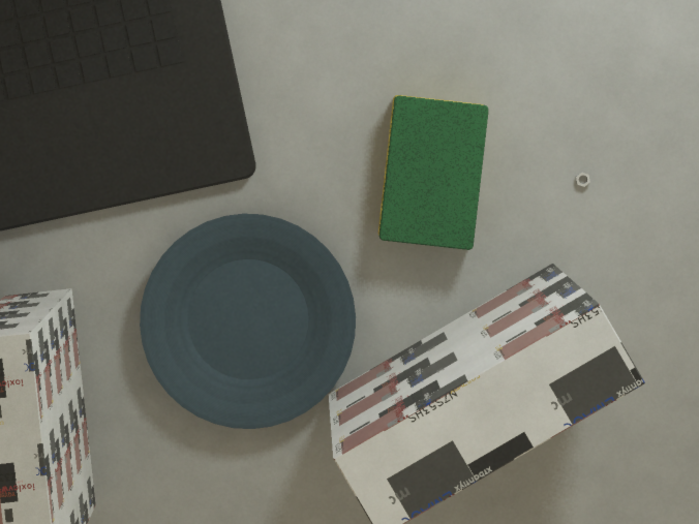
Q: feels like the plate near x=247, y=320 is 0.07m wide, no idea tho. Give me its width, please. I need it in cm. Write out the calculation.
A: Depth ≈ 182.7 cm
Opposite edges: (140, 321), (355, 321)
Span in pixels = 355 - 140 = 215 px
Focal length ≈ 2500 px
Actual span = depth × span in pixels / focal length = 182.7 × 215 / 2500 = 15.7 cm
